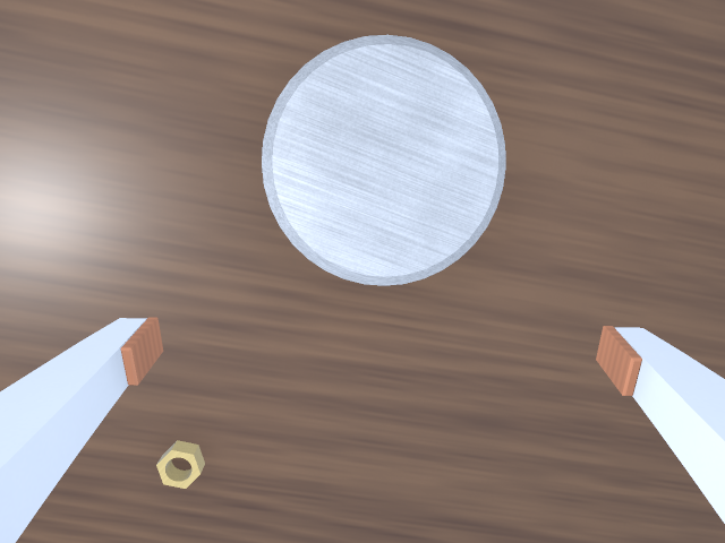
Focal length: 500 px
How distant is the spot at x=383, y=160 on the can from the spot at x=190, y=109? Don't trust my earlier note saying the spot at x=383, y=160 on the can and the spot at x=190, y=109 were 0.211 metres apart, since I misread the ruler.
0.082 metres.

